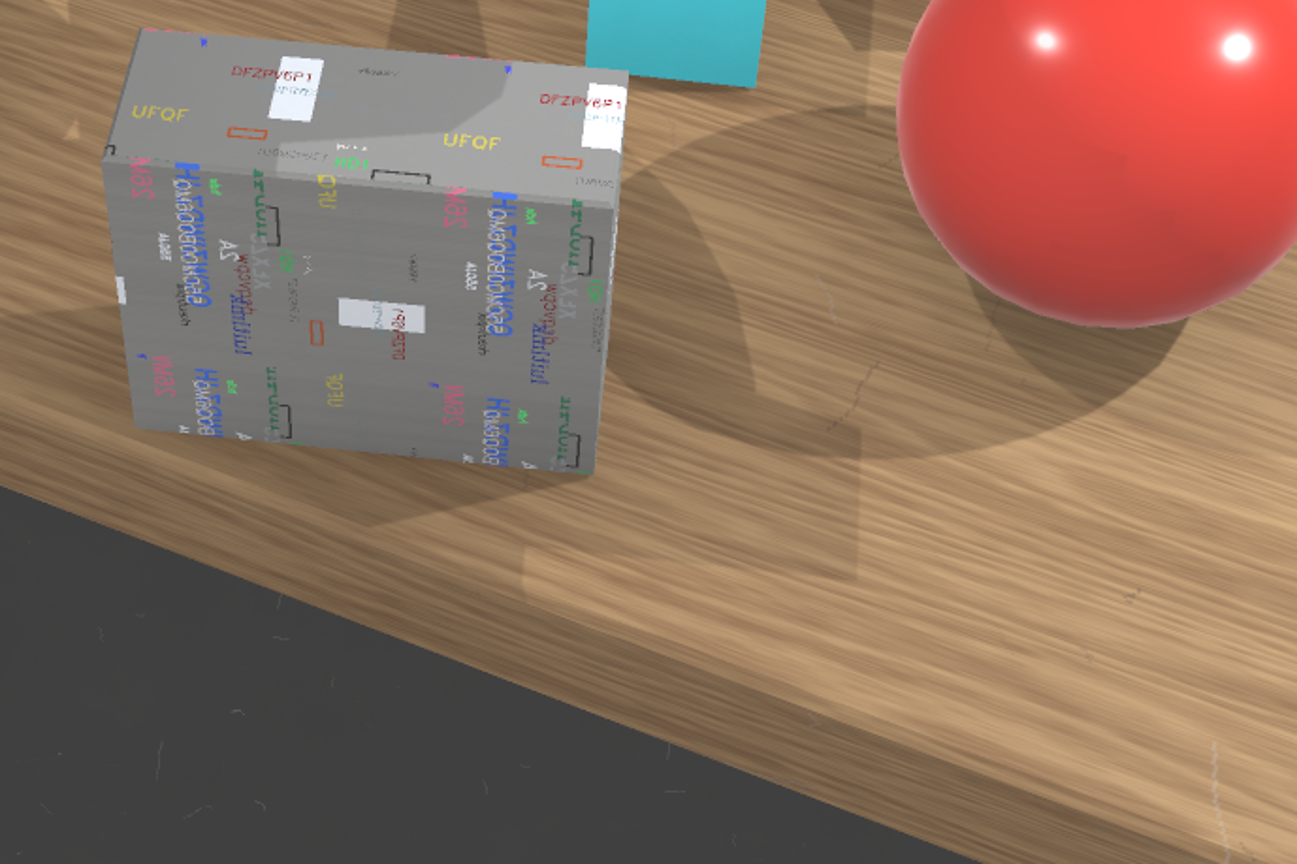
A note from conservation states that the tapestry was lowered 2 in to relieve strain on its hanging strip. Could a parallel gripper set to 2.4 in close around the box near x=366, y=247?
no
